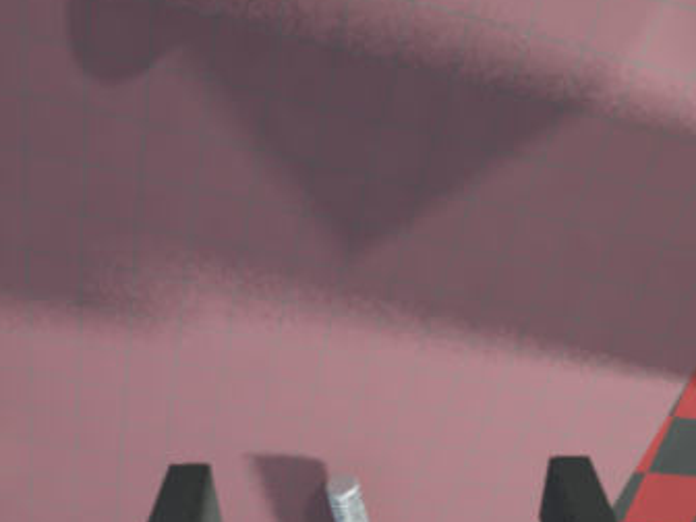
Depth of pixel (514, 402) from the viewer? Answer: about 0.198 m
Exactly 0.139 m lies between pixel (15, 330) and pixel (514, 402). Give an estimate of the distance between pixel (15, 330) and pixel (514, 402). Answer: 0.139 m
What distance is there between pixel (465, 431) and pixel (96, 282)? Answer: about 0.111 m
